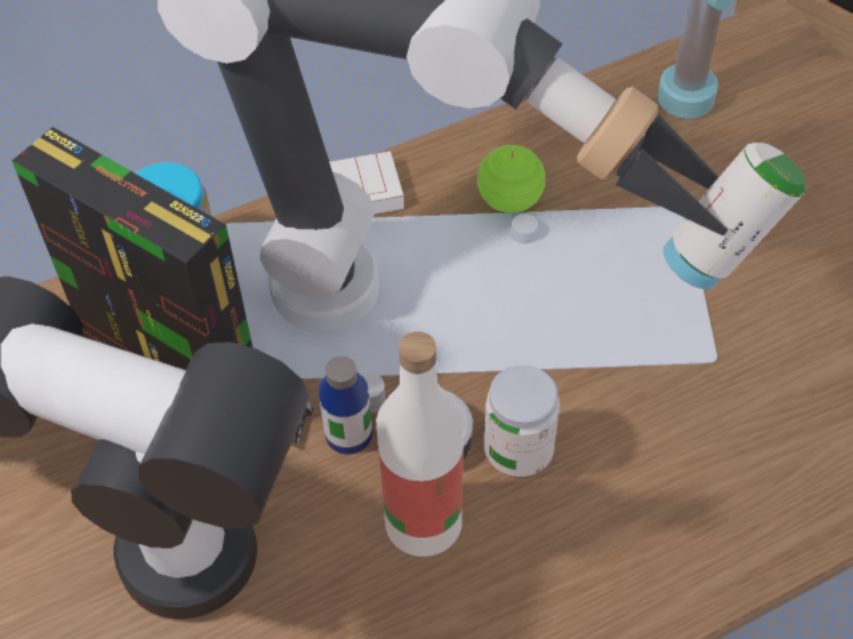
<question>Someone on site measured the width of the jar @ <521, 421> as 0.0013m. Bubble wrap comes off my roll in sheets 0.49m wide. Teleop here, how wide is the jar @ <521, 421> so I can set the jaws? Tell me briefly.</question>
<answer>I think there's been a mix-up: it looks like 0.068m, not 0.0013m.</answer>
